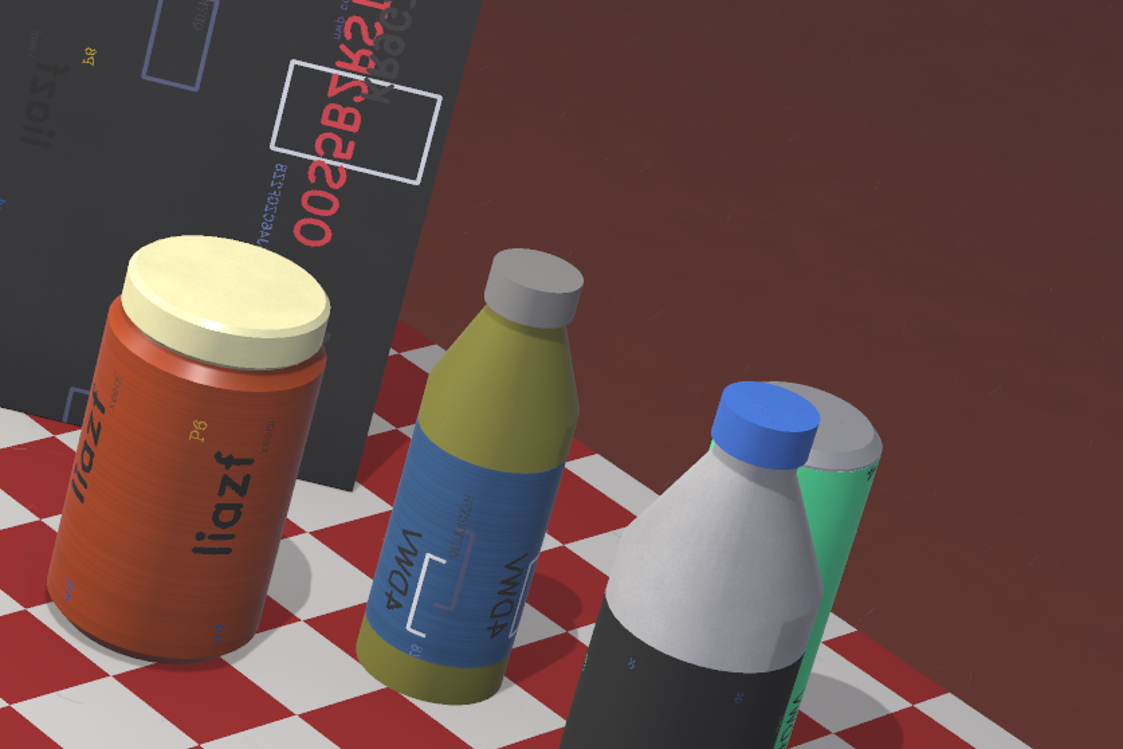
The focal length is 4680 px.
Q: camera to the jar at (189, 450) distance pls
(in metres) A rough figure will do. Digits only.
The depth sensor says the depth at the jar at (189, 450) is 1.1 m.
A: 1.1
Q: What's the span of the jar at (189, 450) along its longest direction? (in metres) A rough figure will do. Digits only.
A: 0.1
